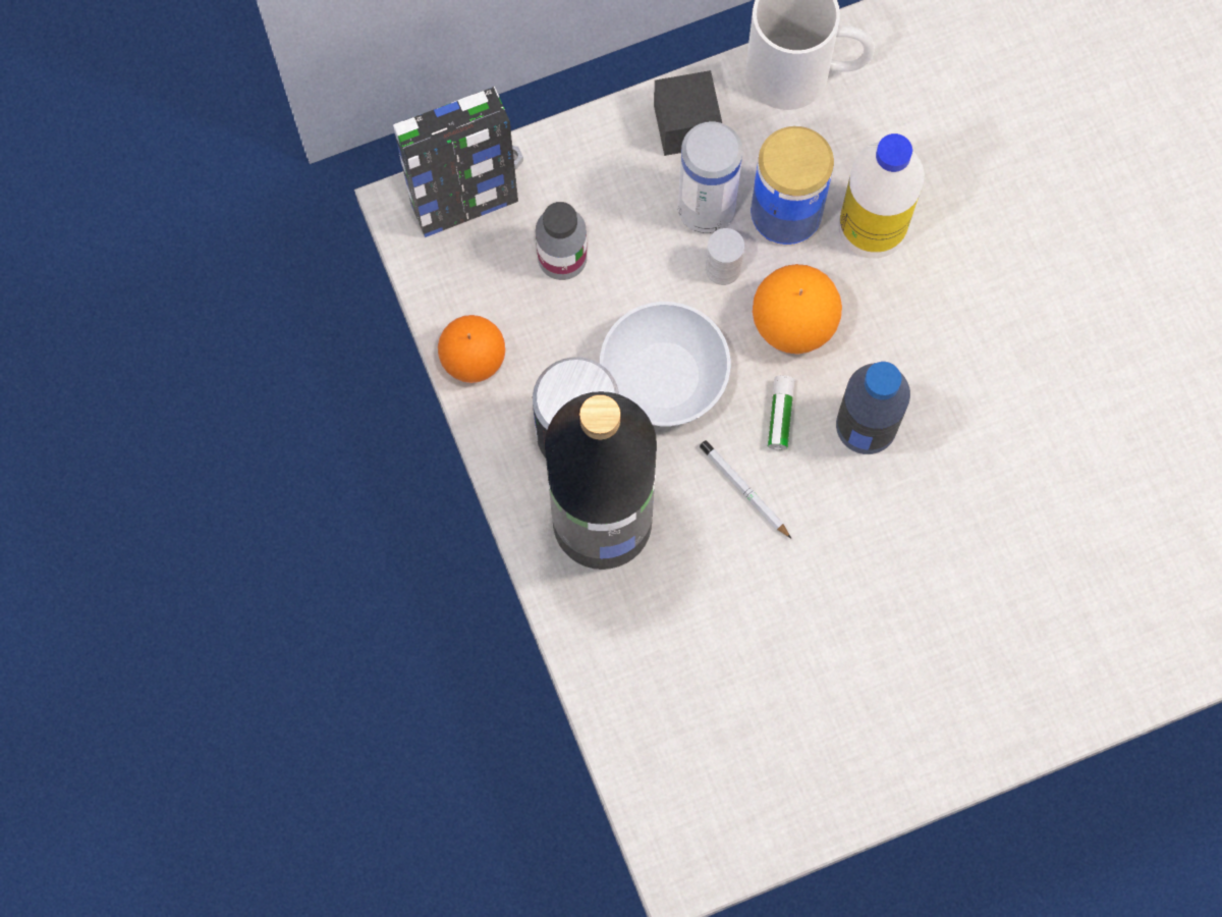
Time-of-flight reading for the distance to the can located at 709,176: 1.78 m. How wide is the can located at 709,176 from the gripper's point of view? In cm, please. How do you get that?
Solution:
Depth ≈ 178.0 cm (your figure)
Edge pixels: (679, 175), (738, 179)
Size in the image = √((738 - 679)² + (179 - 175)²) = 59 px
Focal length ≈ 2210 px
Real size = depth · size in the image / focal length = 178.0 · 59 / 2210 = 4.8 cm
